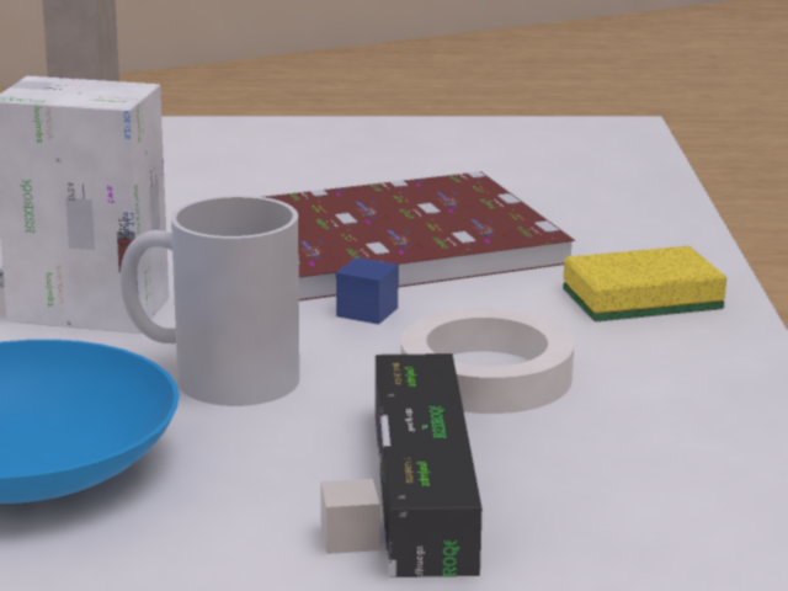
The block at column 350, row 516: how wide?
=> 1.1 inches
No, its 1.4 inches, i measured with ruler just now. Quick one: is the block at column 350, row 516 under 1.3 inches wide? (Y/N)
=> N
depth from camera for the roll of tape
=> 55.2 inches
